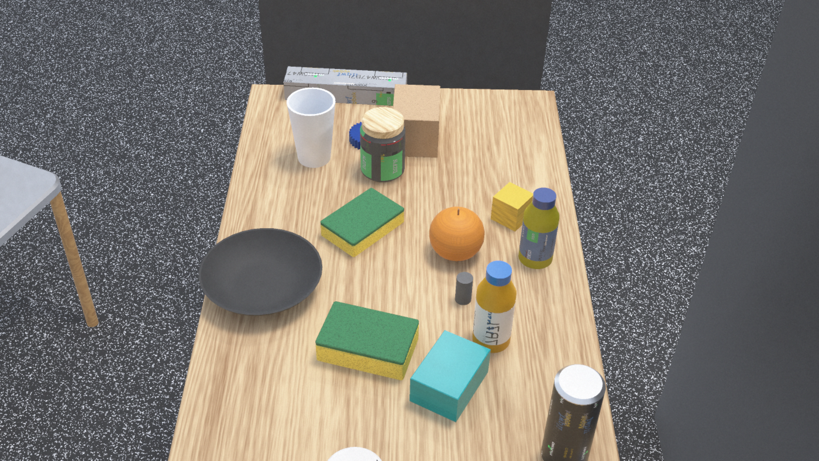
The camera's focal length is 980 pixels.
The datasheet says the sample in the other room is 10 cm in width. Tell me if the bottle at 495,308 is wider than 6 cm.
No.
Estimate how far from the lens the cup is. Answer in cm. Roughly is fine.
Around 141 cm.
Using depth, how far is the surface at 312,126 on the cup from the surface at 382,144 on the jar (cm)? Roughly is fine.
Around 11 cm.
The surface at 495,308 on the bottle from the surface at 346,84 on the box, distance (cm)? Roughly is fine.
Around 57 cm.
